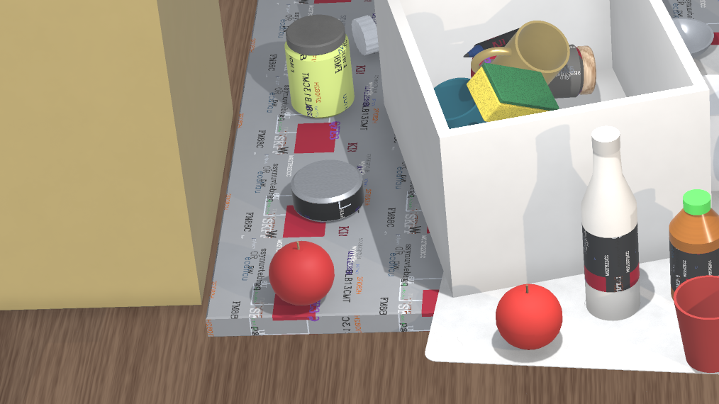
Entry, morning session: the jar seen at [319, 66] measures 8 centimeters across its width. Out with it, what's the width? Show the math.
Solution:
Physical size = 8.0 cm (from the question)
So the width is 8.0 cm.
